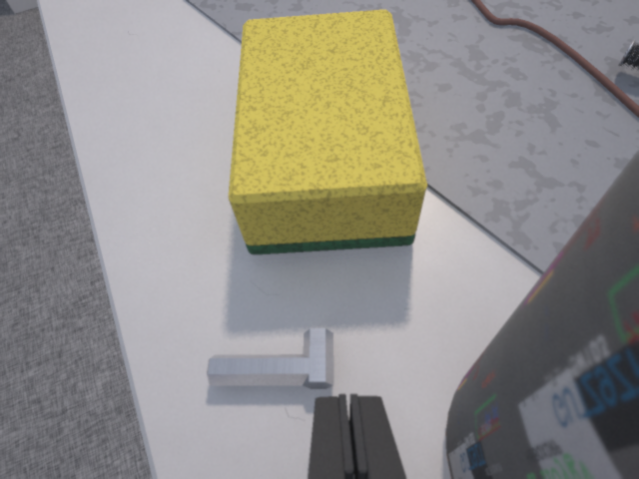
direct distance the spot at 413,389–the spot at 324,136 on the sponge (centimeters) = 8.6
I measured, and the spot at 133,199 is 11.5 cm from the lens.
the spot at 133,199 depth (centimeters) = 11.5
